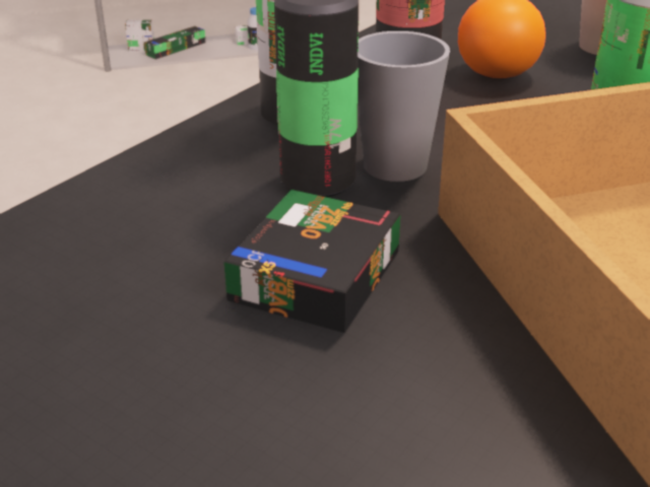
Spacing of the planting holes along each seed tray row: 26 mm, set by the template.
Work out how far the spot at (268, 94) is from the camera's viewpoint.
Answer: Looks like 693 mm.
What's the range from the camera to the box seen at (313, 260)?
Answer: The box seen at (313, 260) sits about 495 mm away.
